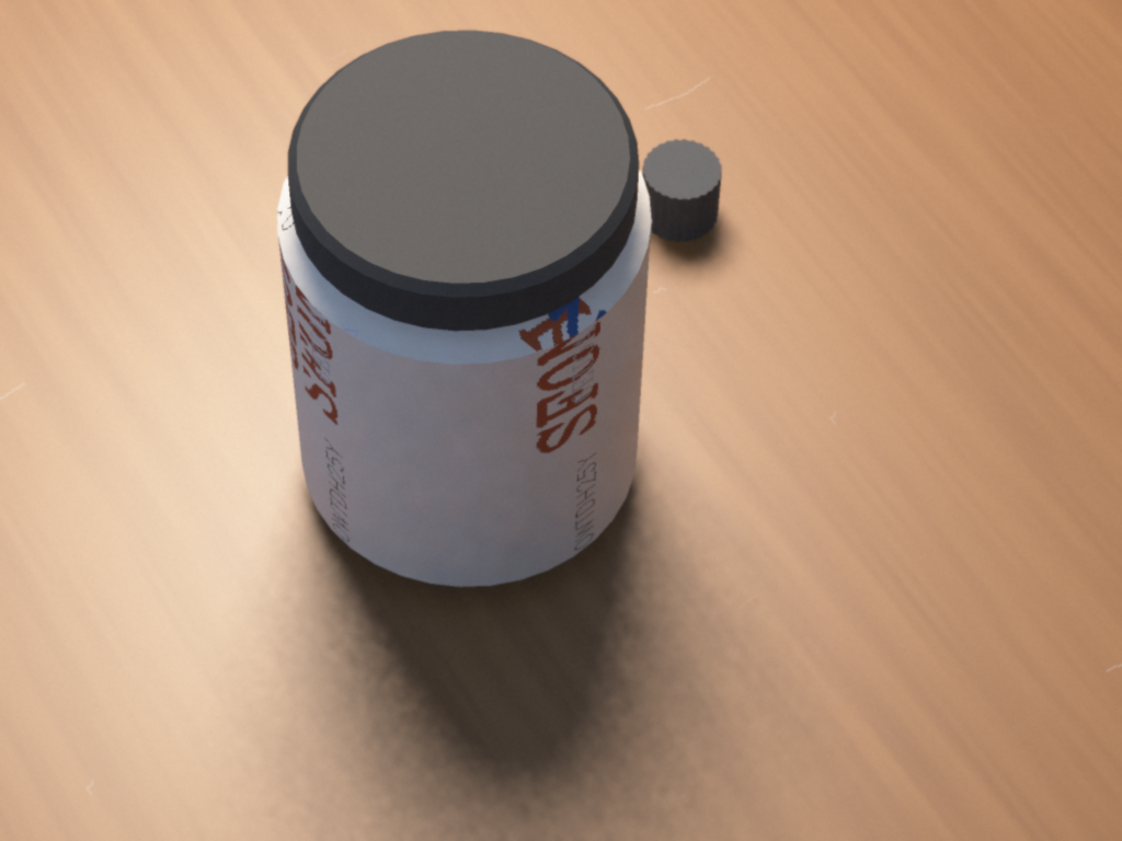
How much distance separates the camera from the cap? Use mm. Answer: 712
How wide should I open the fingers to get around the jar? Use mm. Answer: 76
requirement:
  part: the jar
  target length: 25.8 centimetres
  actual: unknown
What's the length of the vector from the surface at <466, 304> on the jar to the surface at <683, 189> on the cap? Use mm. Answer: 147
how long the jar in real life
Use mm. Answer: 127
